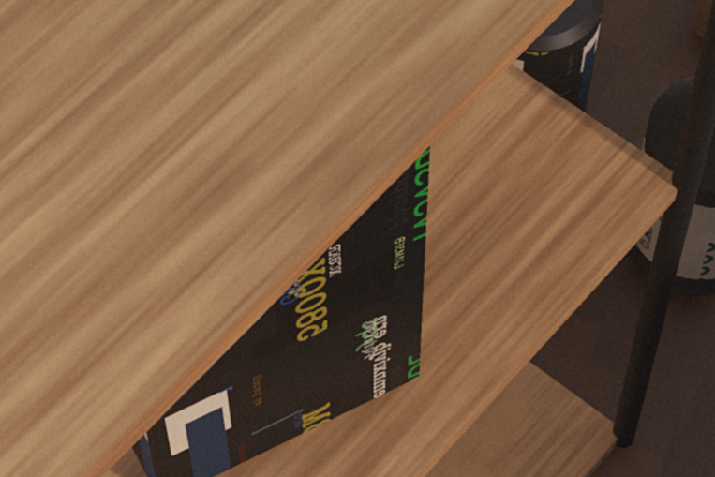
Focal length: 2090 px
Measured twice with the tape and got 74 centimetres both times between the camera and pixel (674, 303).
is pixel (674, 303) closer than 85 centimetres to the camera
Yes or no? yes
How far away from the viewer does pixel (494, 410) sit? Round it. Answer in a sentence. The camera is 71 centimetres from pixel (494, 410).
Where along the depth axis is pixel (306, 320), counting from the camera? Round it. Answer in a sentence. The camera is 48 centimetres from pixel (306, 320).
